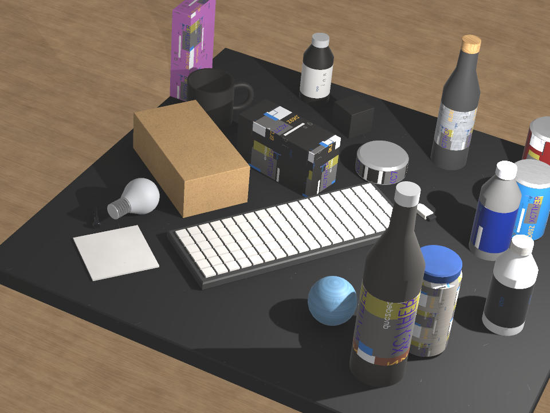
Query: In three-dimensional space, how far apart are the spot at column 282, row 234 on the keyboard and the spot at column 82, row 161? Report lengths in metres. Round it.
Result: 1.4
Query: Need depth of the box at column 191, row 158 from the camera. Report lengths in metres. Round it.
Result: 1.9
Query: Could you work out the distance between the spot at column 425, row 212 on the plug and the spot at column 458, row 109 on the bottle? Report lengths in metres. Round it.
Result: 0.2
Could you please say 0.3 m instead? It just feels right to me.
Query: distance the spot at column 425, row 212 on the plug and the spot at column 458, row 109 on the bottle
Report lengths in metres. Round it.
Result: 0.2
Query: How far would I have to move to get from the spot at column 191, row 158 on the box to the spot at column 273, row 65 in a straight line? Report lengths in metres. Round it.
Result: 0.4
